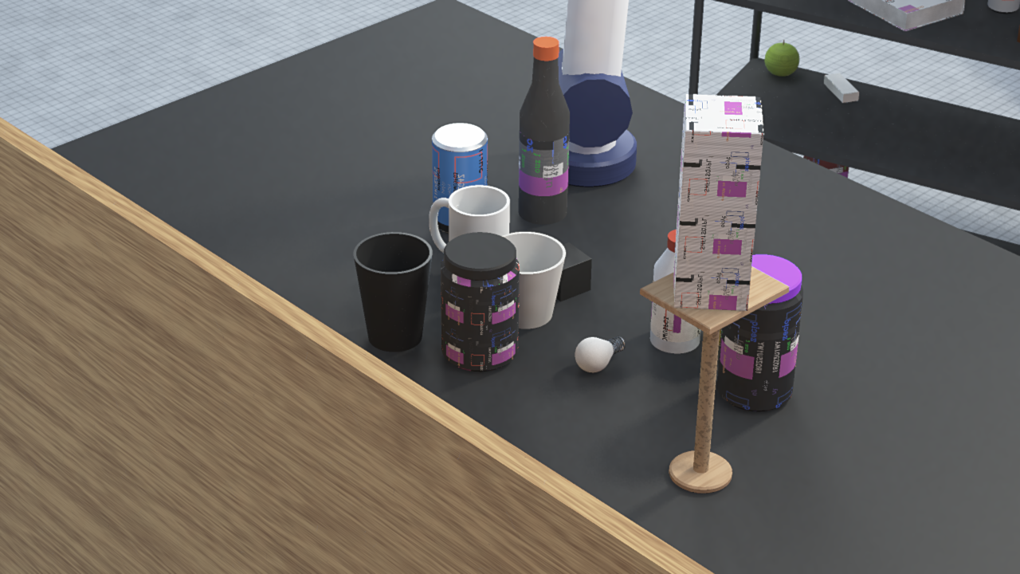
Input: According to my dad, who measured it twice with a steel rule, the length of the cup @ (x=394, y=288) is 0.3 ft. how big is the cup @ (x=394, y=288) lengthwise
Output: 0.3 ft.
